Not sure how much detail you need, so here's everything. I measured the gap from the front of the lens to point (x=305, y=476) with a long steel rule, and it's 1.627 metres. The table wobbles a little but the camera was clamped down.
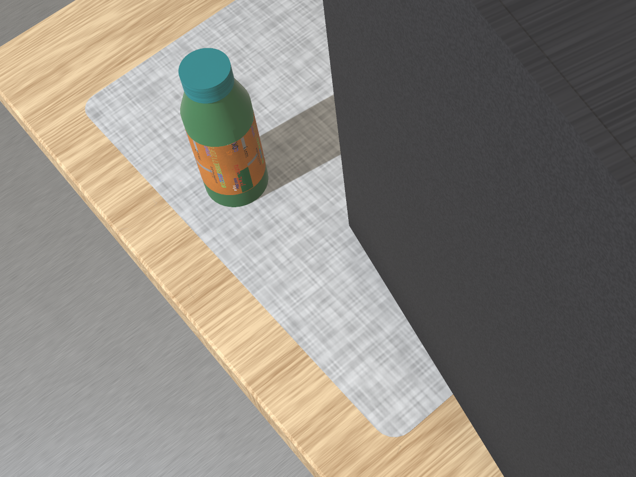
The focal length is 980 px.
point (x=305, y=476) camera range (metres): 1.627
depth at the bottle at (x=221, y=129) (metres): 0.63
